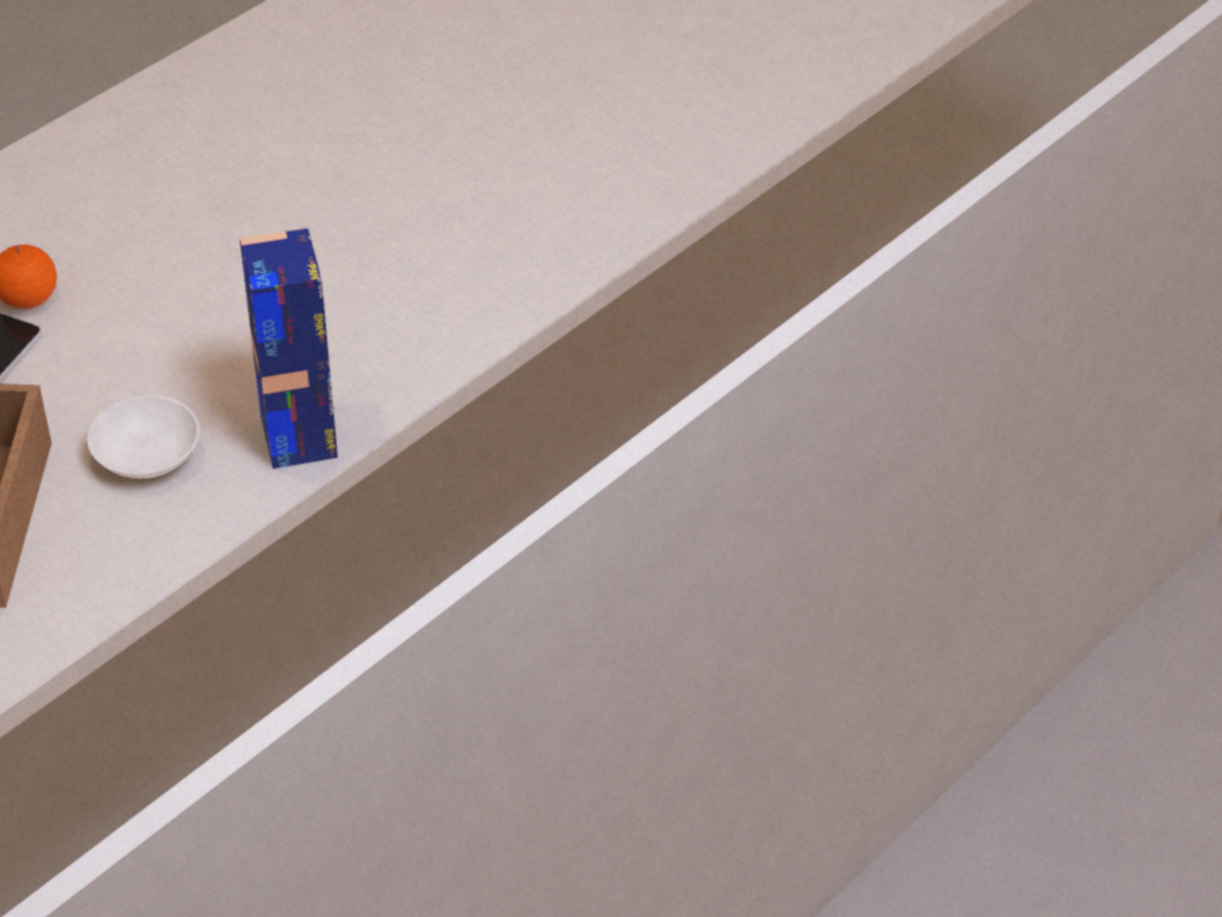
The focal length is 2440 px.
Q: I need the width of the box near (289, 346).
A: 0.06 m
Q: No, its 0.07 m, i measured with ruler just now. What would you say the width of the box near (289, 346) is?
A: 0.07 m
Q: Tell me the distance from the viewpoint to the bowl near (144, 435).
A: 2.49 m
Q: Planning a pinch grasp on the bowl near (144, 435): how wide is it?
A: 0.11 m
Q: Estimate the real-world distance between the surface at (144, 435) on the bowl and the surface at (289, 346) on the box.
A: 0.23 m
